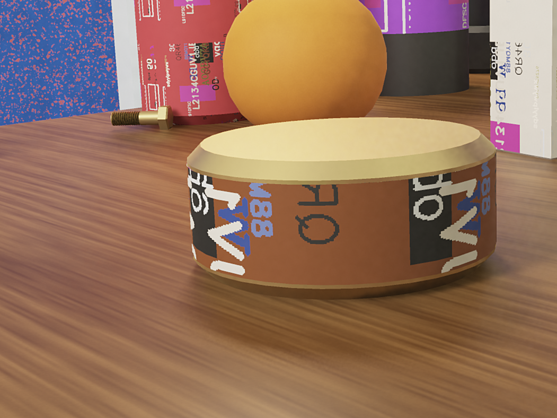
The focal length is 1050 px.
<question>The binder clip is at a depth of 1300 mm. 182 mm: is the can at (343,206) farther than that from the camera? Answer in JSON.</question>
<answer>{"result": true}</answer>
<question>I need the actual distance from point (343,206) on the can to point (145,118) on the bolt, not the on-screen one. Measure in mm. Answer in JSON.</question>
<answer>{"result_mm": 342}</answer>
